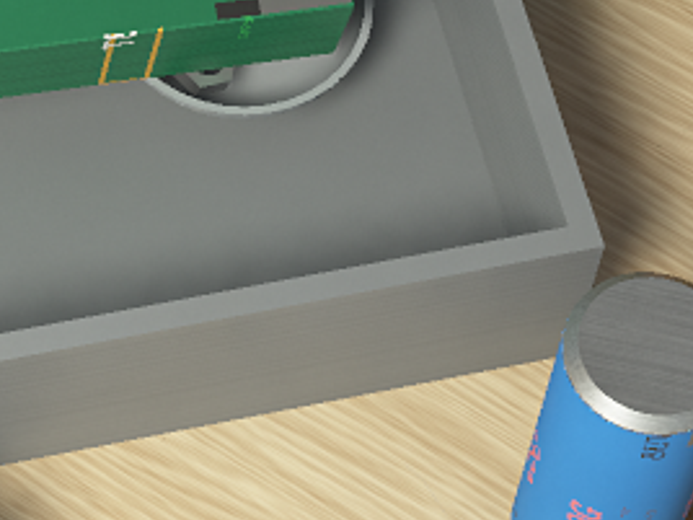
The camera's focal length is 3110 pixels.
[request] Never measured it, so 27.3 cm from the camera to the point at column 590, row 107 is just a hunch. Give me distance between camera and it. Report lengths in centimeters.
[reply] Around 110.1 cm.
